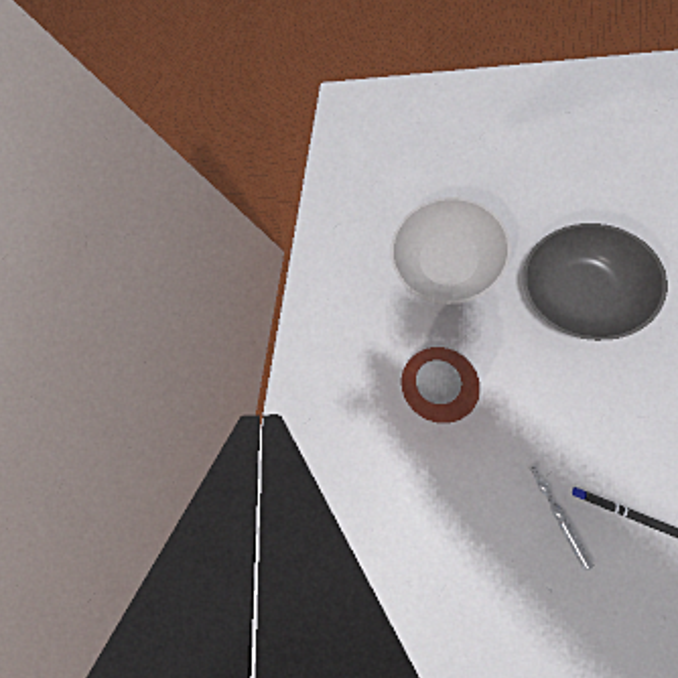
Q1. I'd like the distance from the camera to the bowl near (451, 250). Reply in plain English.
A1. Relative to the camera, the bowl near (451, 250) sits at a depth of 18 in.

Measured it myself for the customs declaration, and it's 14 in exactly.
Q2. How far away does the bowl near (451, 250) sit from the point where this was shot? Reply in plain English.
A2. The camera is separated from the bowl near (451, 250) by 14 in.

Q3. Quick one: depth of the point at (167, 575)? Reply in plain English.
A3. The camera is separated from the point at (167, 575) by 2.3 in.

